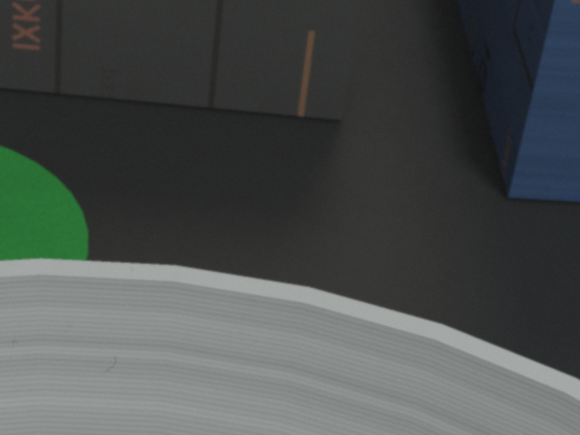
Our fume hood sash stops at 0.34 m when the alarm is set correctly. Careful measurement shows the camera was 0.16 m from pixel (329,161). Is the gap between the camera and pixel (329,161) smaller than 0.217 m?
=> yes
